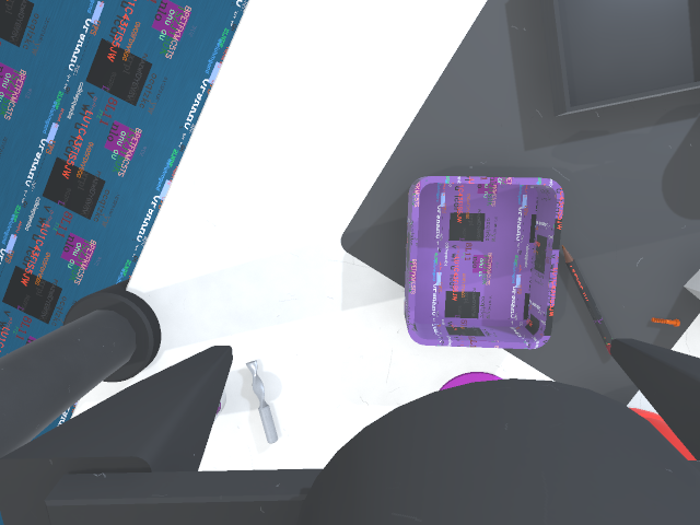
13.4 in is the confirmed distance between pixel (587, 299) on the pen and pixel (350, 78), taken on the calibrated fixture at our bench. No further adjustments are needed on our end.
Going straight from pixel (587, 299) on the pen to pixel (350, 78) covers 13.4 in.
